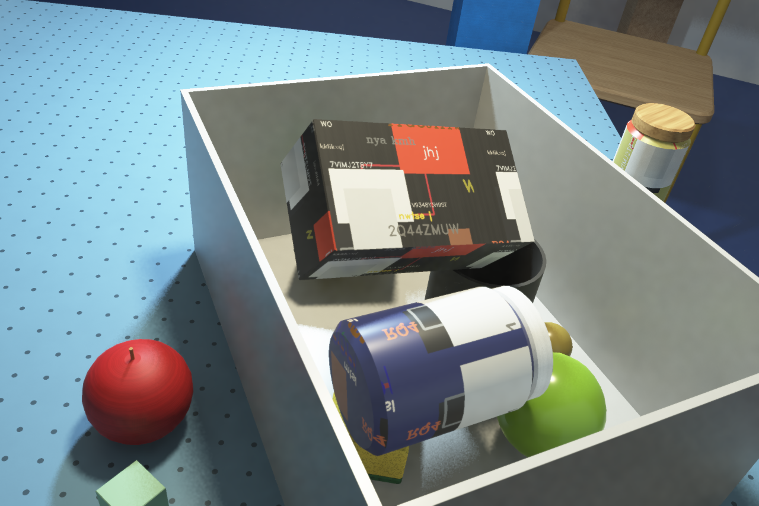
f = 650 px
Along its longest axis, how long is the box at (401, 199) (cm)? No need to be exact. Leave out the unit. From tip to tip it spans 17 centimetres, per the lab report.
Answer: 17
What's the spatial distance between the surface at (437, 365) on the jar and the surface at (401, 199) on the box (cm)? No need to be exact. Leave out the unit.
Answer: 11
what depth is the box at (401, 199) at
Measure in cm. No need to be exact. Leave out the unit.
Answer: 43
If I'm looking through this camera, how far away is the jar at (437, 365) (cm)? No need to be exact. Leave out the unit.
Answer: 38
